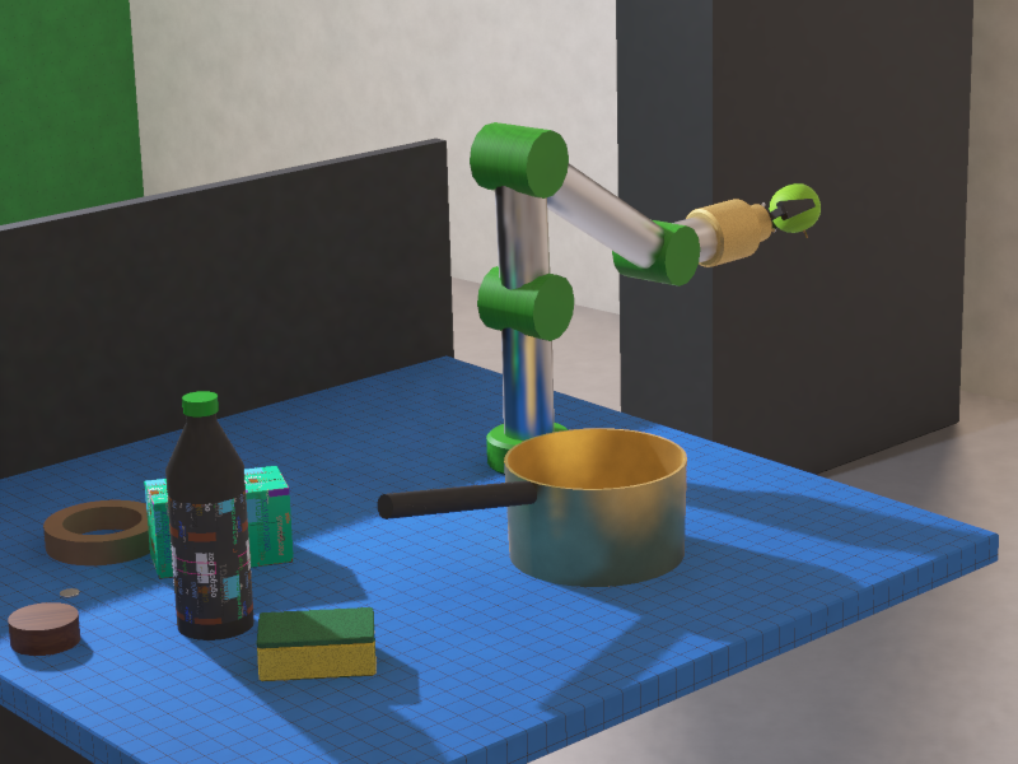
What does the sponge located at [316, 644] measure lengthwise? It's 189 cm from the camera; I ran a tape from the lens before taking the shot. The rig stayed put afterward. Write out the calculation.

Distance = 189.0 cm (as stated)
Opposite edges: (257, 647), (375, 641)
Size in pixels = √((375 − 257)² + (647 − 641)²) = 118 px
Focal length ≈ 2330 px
True size = distance × size in pixels ÷ focal length = 189.0 × 118 ÷ 2330 = 9.6 cm
